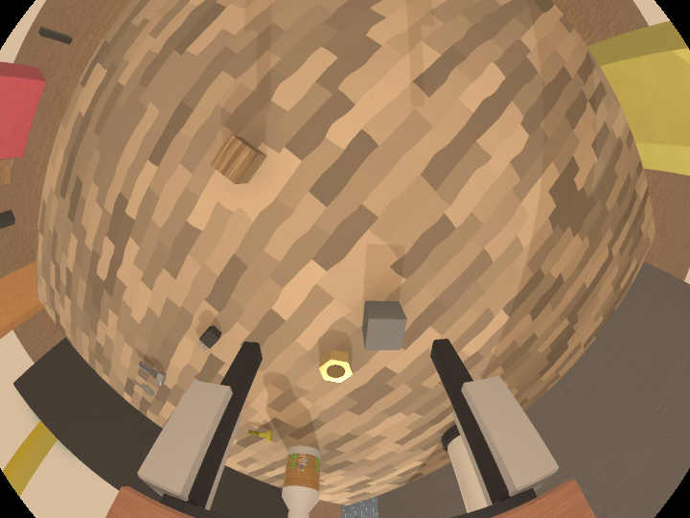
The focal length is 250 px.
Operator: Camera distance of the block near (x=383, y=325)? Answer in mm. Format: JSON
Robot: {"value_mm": 212}
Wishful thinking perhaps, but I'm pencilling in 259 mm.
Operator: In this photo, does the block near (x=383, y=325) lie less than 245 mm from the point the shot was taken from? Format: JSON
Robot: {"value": true}
